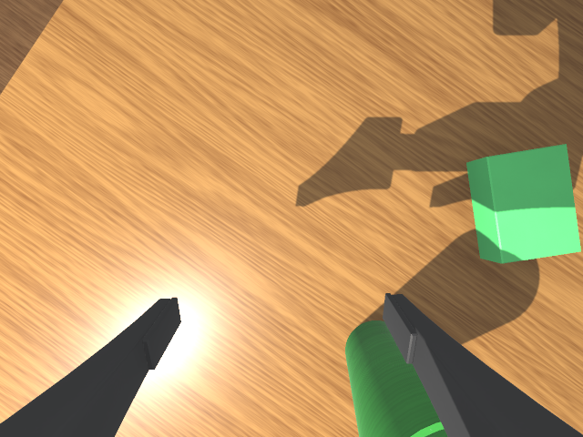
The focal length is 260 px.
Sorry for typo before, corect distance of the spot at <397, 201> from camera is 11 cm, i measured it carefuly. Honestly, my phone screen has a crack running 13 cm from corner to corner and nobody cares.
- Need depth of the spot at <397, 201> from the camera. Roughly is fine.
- 11 cm
